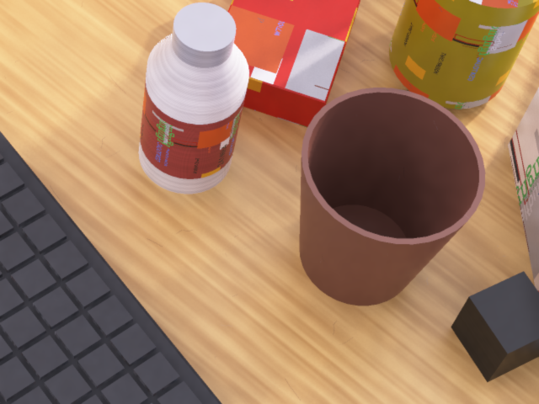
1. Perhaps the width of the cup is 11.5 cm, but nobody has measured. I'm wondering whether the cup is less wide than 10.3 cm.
Yes
